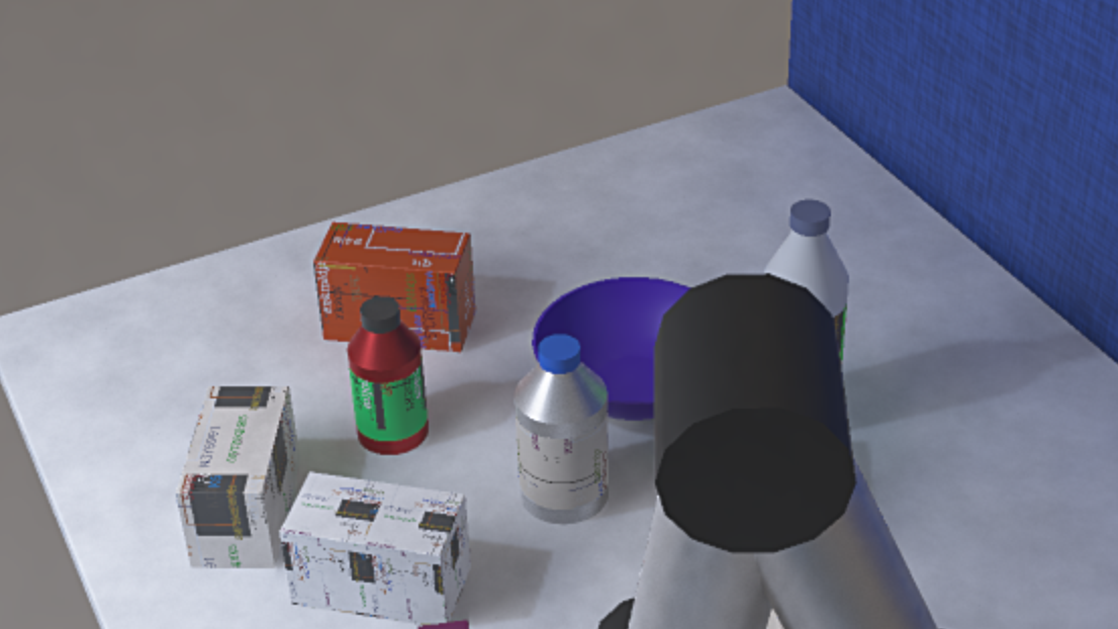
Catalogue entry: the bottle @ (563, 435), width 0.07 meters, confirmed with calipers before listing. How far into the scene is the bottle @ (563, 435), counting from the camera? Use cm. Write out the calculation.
Physical size = 7.0 cm (from the question)
Endpoints: (516, 431), (607, 426)
Apparent size = √((607 - 516)² + (431 - 426)²) = 91 px
Focal length ≈ 1840 px
Distance from the camera = focal length · physical size / apparent size = 1840 · 7.0 / 91 = 141.5 cm
